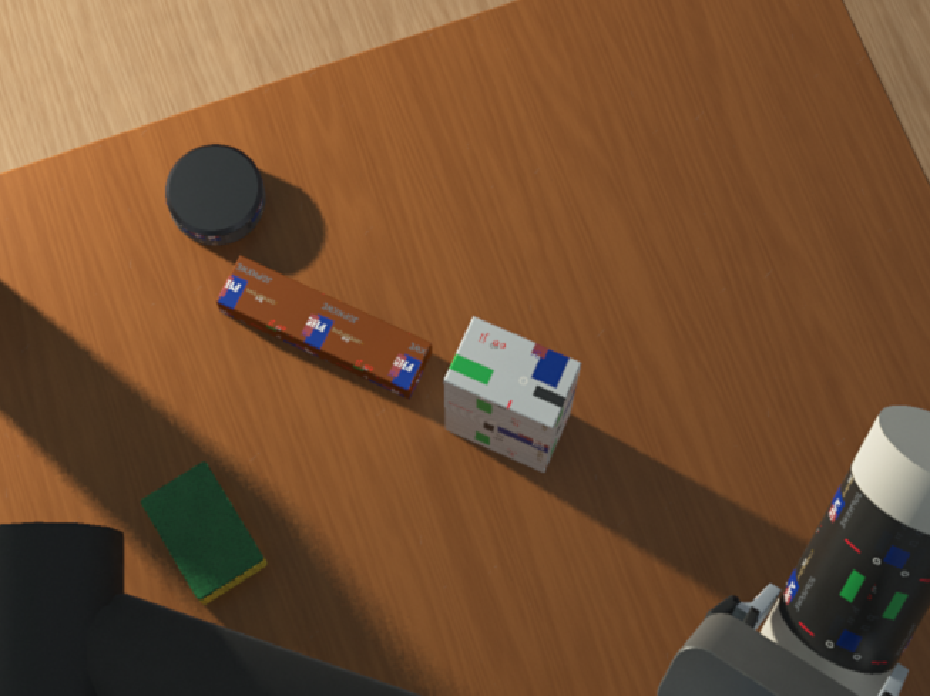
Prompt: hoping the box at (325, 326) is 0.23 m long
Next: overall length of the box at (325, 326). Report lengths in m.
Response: That's around 0.18 m.

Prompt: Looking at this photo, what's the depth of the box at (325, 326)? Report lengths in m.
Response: Maybe 1.72 m.

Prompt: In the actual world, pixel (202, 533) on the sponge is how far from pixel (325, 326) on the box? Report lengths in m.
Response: The distance is about 0.2 m.

